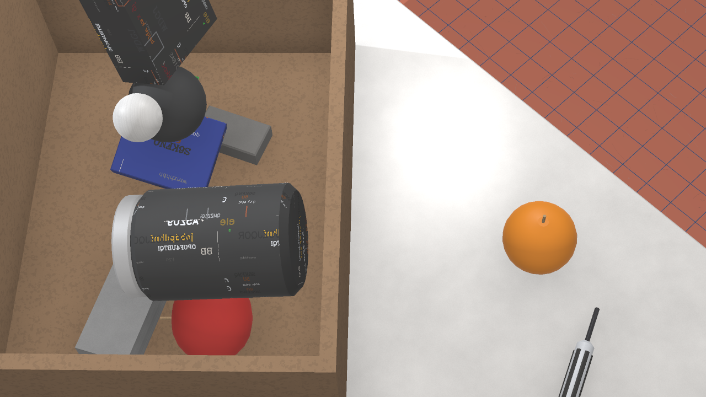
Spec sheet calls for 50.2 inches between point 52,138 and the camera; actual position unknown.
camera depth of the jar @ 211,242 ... 34.4 inches
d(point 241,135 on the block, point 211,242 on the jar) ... 8.6 inches
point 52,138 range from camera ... 43.3 inches
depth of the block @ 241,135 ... 42.2 inches
